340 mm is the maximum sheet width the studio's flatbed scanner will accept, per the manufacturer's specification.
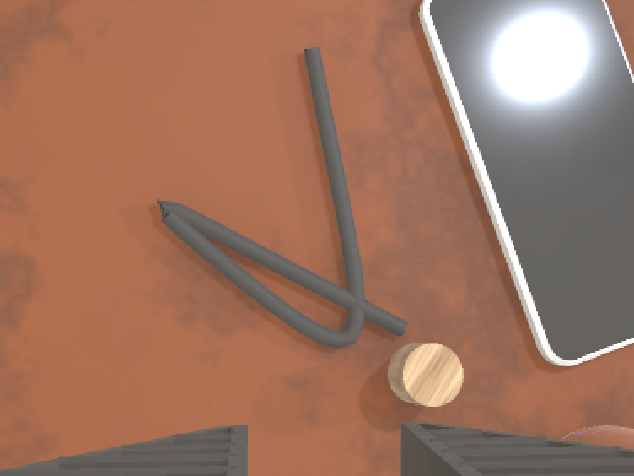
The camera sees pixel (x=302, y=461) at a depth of 383 mm.
